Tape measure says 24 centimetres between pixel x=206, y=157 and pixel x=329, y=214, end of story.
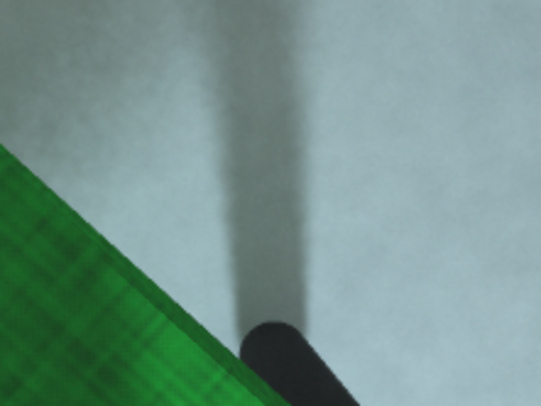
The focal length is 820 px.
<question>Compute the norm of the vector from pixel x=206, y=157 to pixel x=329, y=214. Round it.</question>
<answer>It comes to 24 centimetres.</answer>
